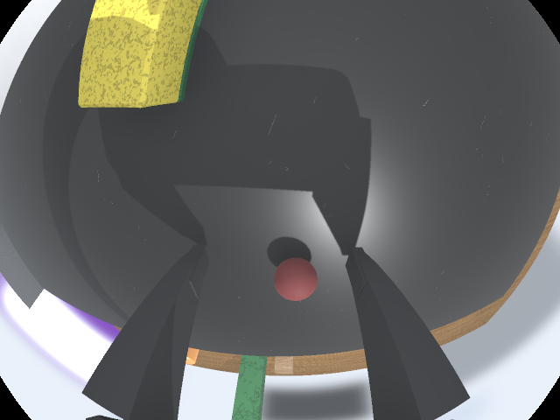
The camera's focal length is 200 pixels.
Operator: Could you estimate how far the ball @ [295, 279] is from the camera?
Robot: approx. 13.2 cm
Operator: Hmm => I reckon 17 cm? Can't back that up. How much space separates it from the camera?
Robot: approx. 13.2 cm
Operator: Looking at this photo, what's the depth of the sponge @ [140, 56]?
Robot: approx. 5.4 cm
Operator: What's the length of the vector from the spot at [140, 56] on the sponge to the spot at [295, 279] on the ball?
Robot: approx. 15.4 cm
